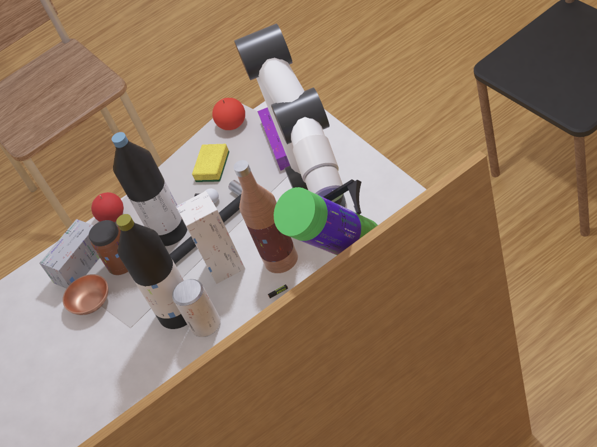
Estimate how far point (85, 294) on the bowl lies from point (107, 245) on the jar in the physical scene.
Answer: roughly 0.14 metres
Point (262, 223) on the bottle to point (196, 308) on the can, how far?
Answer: roughly 0.22 metres
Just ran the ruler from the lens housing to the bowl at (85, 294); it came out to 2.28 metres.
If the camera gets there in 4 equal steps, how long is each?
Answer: 0.57 metres
